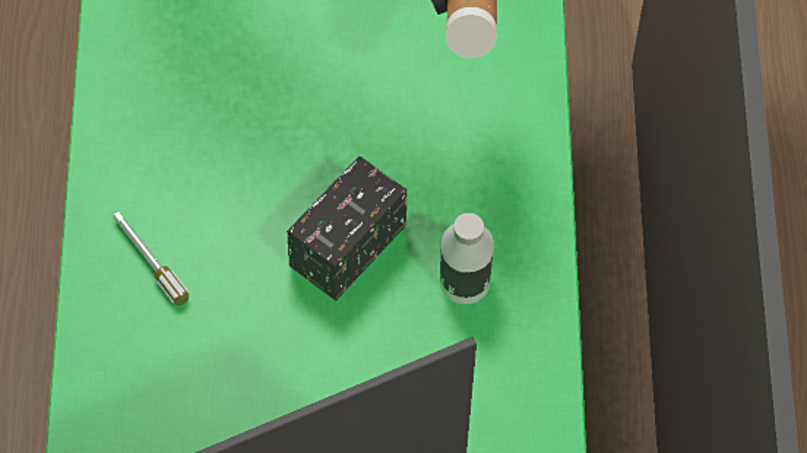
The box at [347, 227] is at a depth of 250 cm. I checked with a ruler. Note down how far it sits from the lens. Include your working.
Distance from the camera ≈ 250.0 cm, as given
There's nothing to calculate: the depth is 250.0 cm.
